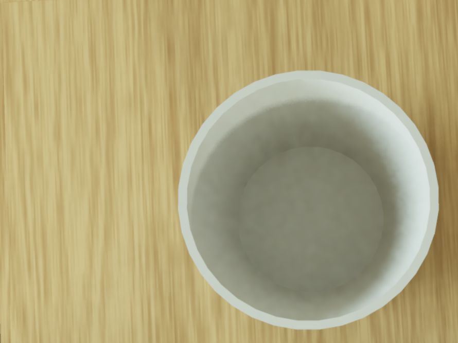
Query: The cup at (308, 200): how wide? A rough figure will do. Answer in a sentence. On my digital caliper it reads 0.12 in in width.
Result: That 0.12 in doesn't fit this picture. I'd estimate 4 in.
